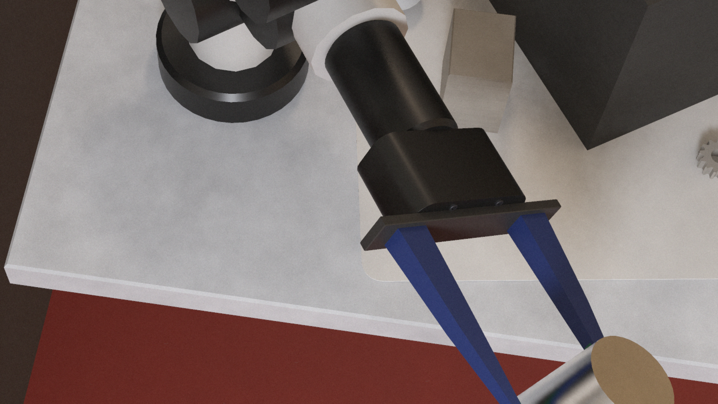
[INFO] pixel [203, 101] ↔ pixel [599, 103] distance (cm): 27
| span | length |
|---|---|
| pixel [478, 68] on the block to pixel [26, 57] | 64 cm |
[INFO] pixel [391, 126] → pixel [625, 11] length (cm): 19
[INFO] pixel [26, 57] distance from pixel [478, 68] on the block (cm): 64
